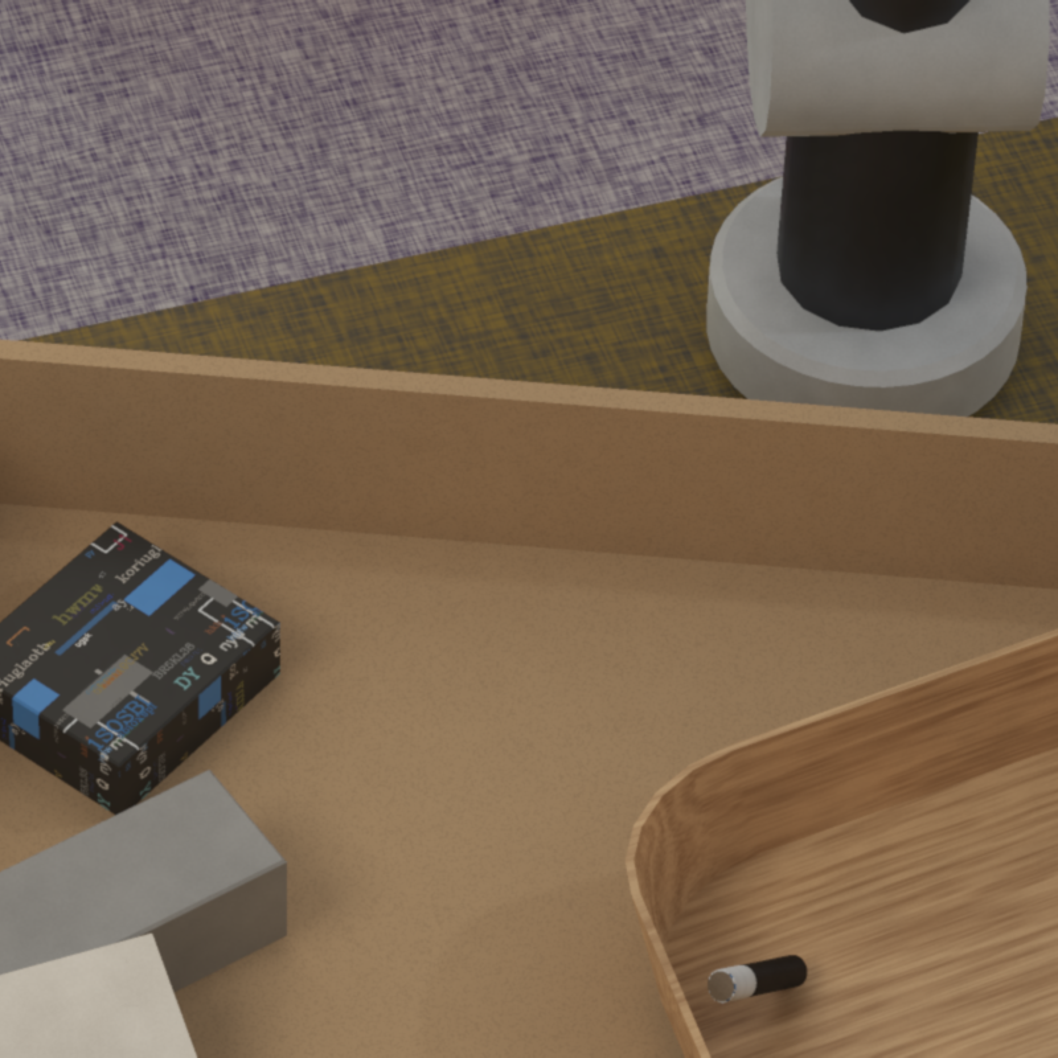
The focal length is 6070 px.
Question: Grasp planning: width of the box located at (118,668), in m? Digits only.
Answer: 0.09

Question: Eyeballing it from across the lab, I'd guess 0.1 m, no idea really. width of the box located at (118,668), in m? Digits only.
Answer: 0.09

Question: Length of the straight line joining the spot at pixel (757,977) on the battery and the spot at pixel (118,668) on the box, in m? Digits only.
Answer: 0.25

